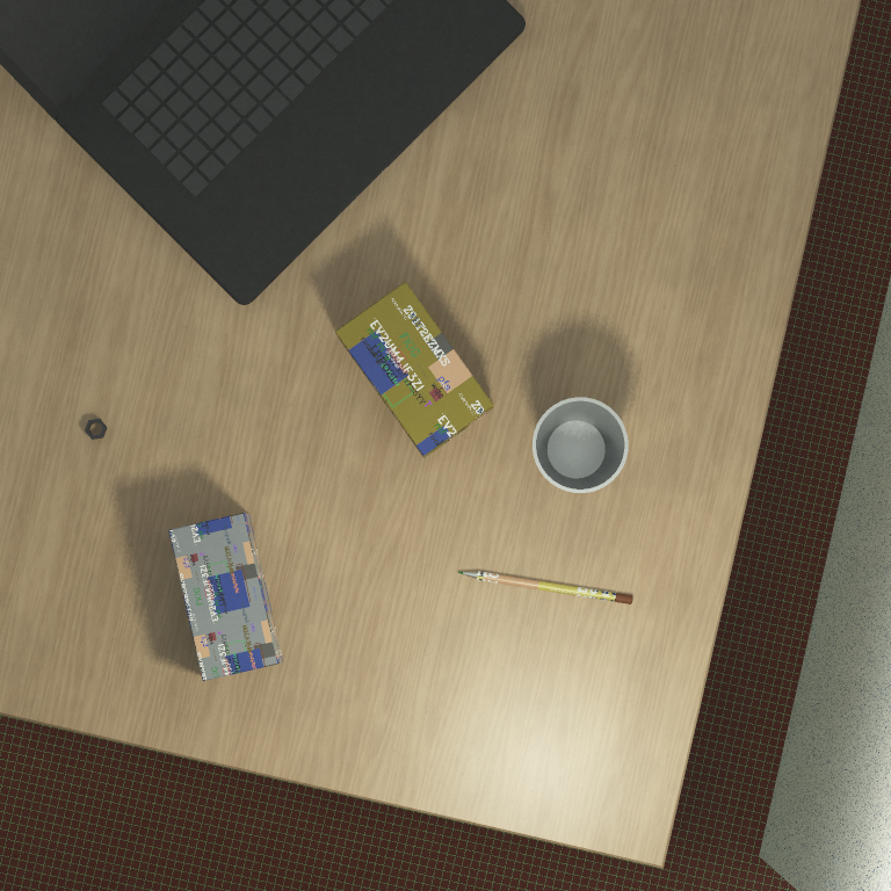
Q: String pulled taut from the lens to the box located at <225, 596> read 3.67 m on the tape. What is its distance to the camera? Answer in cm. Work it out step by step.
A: Distance from the camera = 367.0 cm, as given
So the depth is 367.0 cm.
